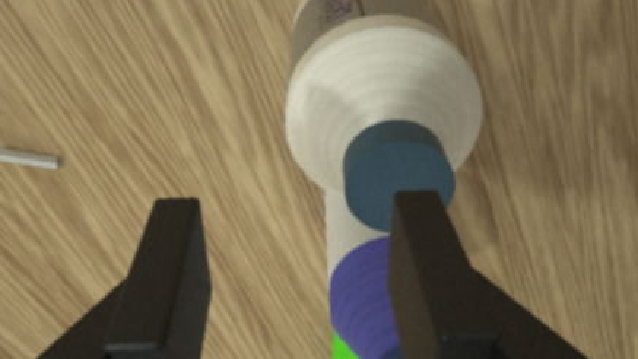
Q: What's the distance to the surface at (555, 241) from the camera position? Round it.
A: 0.33 meters
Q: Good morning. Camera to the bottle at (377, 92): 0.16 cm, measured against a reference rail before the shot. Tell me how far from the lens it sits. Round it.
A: It looks closer to 0.16 meters, so I'd double-check that 0.16 cm.
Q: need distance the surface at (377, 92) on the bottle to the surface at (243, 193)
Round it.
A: 0.17 meters
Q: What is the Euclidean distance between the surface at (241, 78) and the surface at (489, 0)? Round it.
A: 0.12 meters
